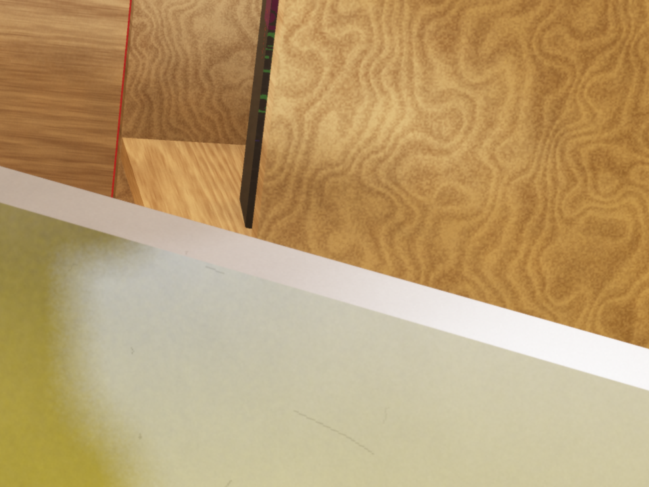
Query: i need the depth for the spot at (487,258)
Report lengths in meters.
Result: 0.753 m
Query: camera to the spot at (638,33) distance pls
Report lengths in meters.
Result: 0.735 m
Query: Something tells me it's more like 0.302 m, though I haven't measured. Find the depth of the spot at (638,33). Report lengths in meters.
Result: 0.735 m
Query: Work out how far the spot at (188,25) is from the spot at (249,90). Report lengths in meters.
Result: 0.044 m
